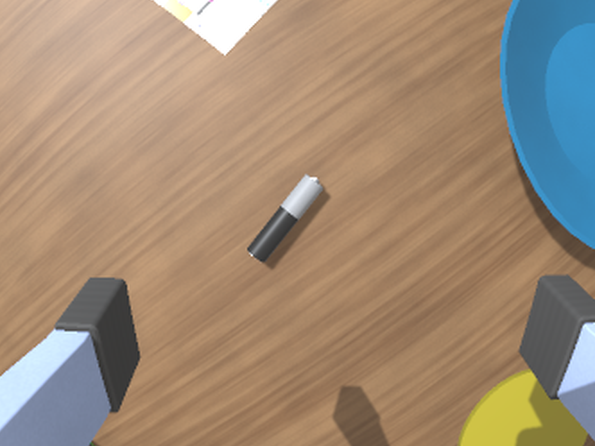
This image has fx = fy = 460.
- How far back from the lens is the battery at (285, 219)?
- approx. 205 mm
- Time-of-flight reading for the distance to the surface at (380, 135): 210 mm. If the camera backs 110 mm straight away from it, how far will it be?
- 320 mm
